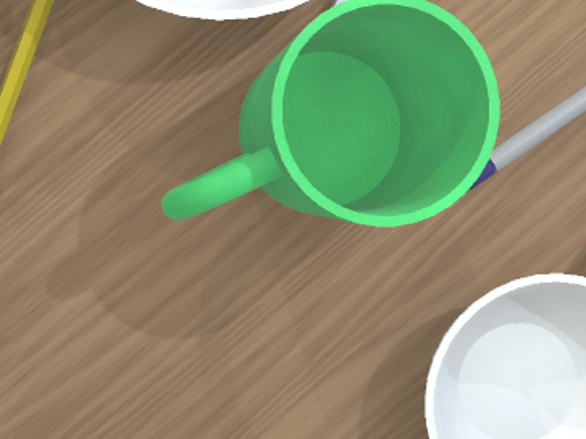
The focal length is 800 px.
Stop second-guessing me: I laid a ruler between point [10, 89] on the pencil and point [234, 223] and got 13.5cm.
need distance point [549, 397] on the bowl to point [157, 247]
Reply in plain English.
It comes to 22.9cm.
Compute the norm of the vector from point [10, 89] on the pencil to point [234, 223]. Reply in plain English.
13.5cm, going by the figure you gave.
